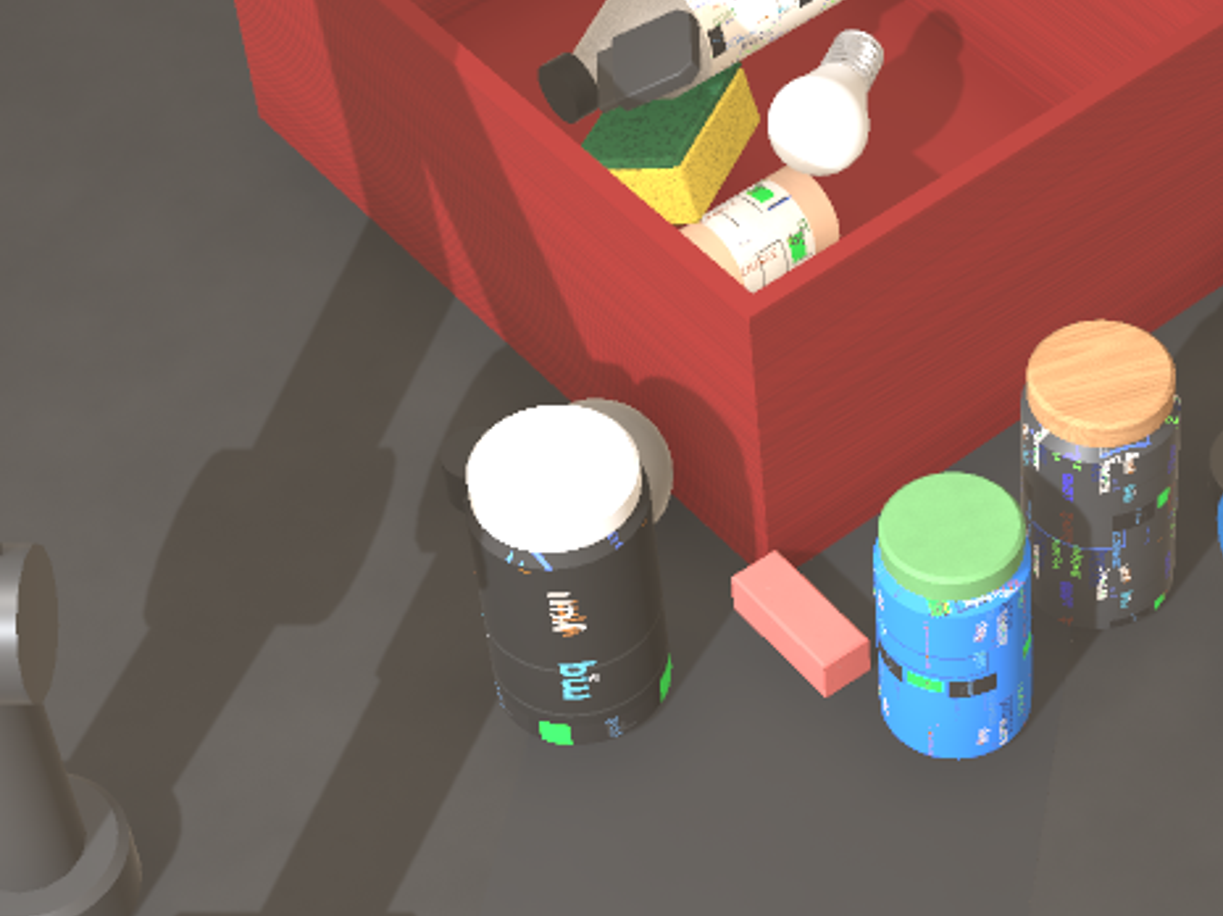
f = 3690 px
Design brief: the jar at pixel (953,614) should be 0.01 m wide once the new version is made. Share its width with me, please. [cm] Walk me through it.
Distance ~ 149.9 cm
Endpoints: (877, 614), (1029, 614)
Apparent span = 1029 - 877 = 152 px
Physical span = distance * apparent span / focal length = 149.9 * 152 / 3690 = 6.2 cm
